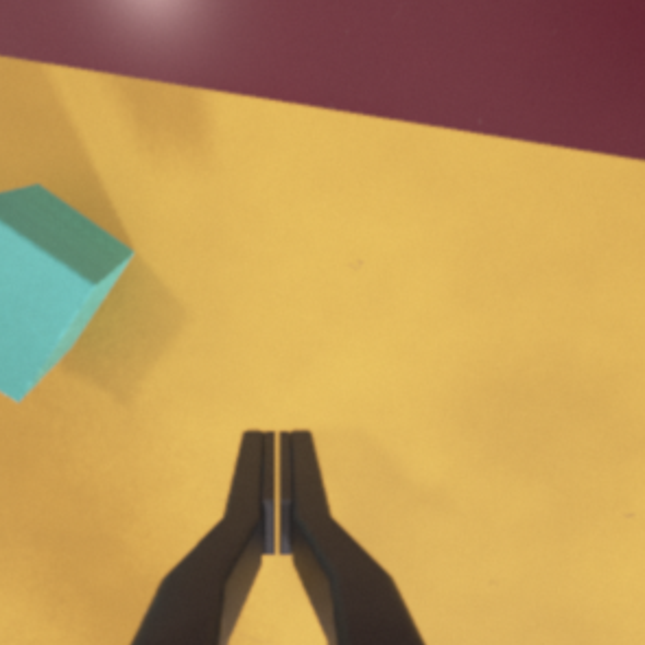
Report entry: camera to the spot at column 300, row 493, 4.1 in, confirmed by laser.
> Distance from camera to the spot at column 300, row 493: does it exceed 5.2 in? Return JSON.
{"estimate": false}
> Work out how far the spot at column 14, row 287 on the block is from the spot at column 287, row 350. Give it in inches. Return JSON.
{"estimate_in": 2.9}
